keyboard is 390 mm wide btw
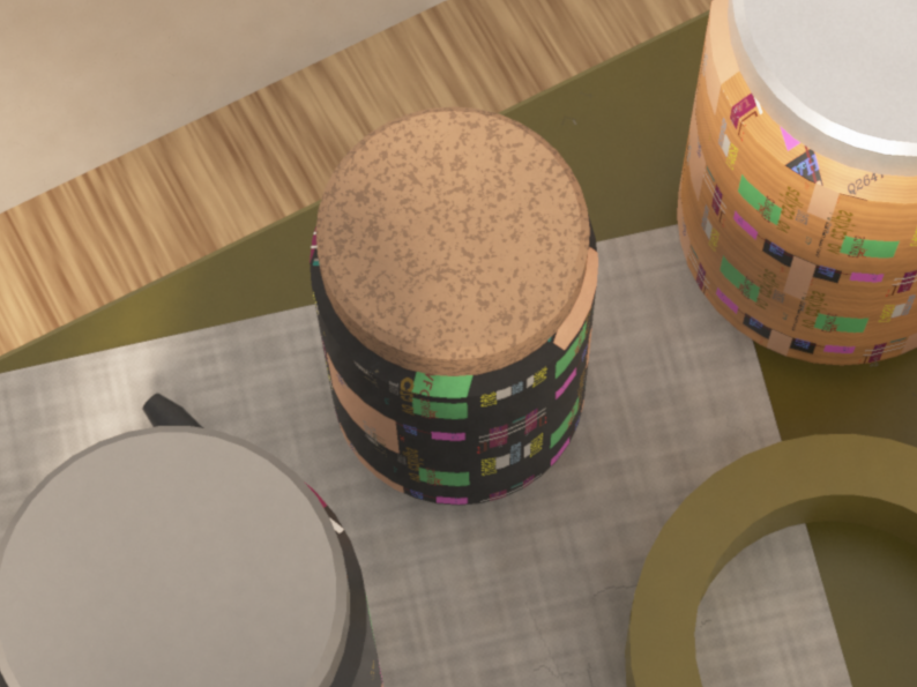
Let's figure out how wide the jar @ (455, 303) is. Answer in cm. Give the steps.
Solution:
Distance ≈ 57.2 cm
Opposite edges: (312, 290), (591, 320)
Size in pixels = √((591 - 312)² + (320 - 290)²) = 281 px
Focal length ≈ 2520 px
Physical size = distance · size in pixels / focal length = 57.2 · 281 / 2520 = 6.4 cm
